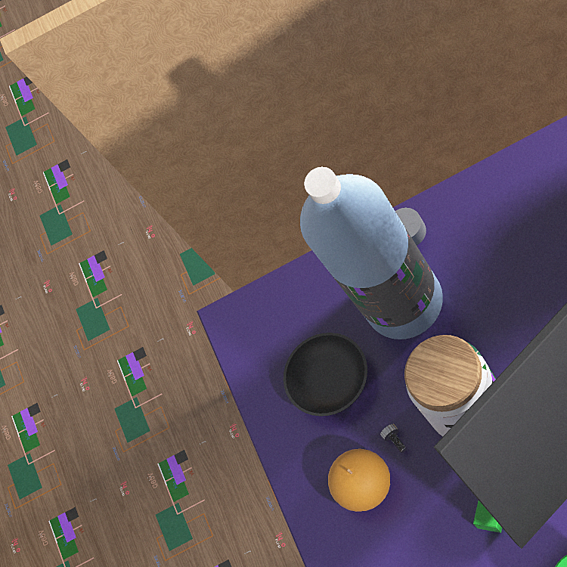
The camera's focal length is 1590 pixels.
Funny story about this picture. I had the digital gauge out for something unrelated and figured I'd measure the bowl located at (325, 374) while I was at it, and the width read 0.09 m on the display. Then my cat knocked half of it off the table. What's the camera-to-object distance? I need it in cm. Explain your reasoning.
Real span = 9.0 cm (your figure)
Edges: (283, 374), (367, 374)
Span in the image = 367 - 283 = 84 px
Depth = focal length · real span / span in the image = 1590 · 9.0 / 84 = 170.4 cm
